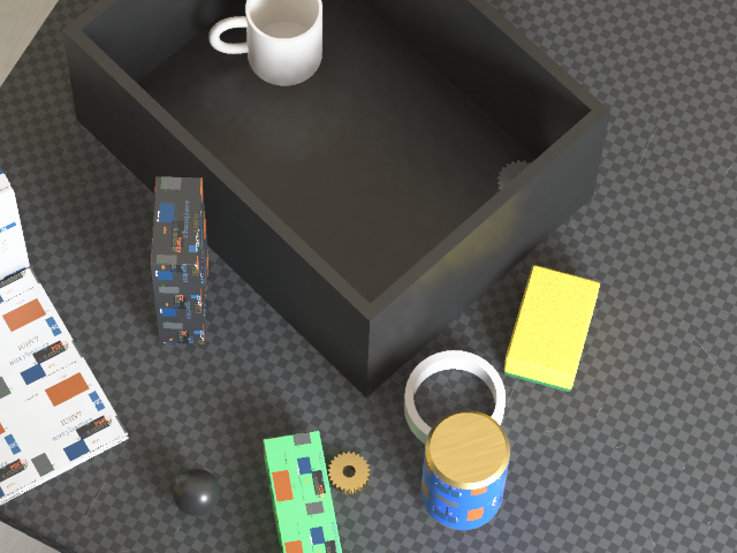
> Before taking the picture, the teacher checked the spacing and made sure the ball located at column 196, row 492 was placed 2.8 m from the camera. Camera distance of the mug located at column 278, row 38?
About 2.96 m
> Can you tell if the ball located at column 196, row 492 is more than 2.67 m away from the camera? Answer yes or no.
Yes
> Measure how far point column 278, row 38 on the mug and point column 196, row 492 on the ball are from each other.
About 0.5 m
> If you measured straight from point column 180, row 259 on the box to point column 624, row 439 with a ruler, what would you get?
About 0.5 m
